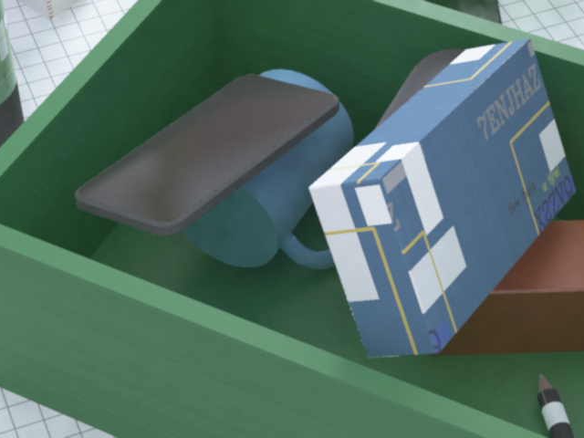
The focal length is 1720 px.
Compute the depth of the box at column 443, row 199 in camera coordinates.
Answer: The box at column 443, row 199 sits about 79.3 cm away.
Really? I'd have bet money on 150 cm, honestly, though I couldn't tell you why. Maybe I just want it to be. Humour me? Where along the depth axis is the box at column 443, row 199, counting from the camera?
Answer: About 79.3 cm.
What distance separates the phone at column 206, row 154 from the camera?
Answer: 88.5 cm or so.
